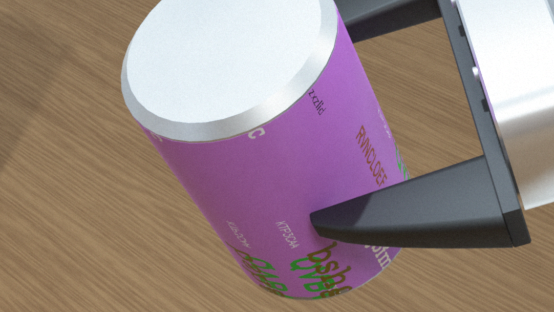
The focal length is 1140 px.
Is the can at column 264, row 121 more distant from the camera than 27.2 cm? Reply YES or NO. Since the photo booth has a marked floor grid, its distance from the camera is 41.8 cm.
YES
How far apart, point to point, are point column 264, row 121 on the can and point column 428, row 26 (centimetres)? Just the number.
384.8
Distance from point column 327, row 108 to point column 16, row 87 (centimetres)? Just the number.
316.8
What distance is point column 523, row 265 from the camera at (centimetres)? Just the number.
279.6
